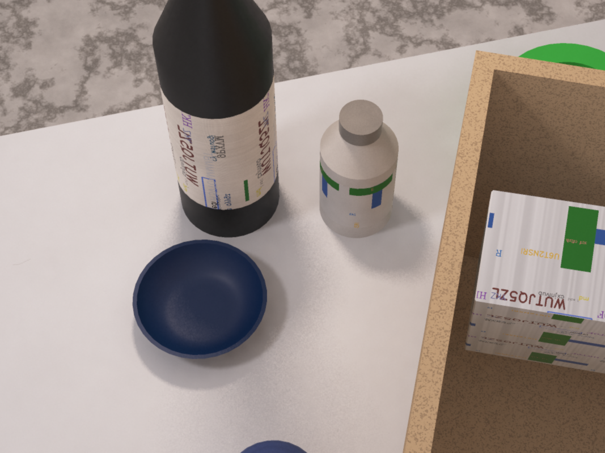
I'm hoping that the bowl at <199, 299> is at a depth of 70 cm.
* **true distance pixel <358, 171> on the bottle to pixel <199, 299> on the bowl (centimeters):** 15
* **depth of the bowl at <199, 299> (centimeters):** 84
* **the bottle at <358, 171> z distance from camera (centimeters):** 80
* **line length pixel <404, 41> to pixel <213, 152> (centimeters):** 140
